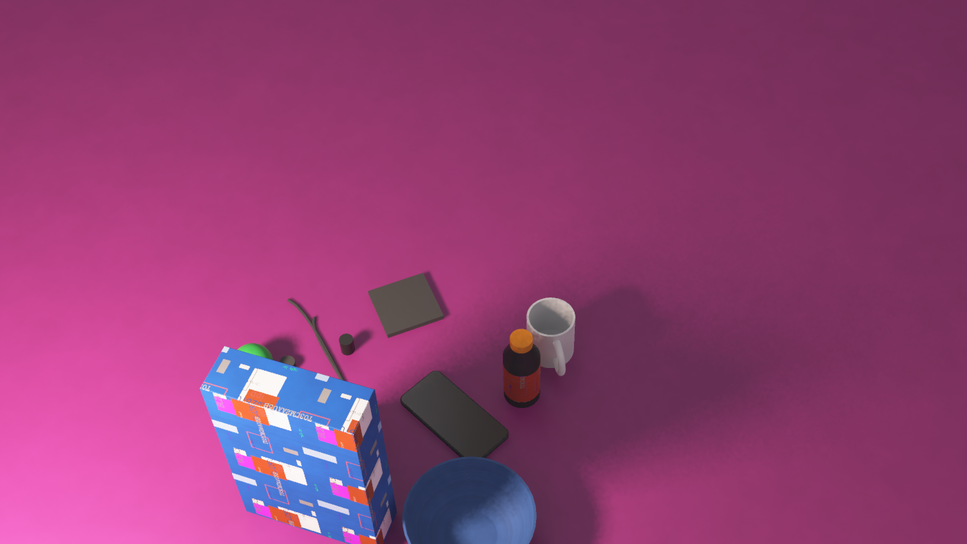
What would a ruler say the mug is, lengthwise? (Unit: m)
about 0.1 m

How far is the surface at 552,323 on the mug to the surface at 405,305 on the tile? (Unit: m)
about 0.22 m

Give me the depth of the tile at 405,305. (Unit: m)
about 1.8 m

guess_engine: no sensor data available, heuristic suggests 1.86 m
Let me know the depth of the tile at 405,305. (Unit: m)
about 1.8 m

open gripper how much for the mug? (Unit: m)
about 0.06 m

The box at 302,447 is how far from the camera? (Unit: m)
about 1.41 m

